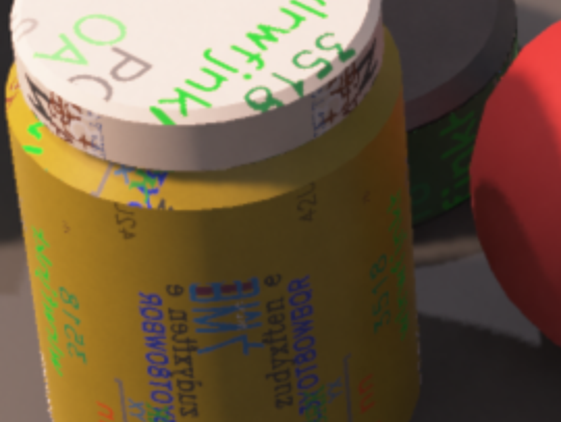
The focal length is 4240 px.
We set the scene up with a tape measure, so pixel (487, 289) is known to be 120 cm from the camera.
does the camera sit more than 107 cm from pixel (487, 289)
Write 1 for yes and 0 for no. 1
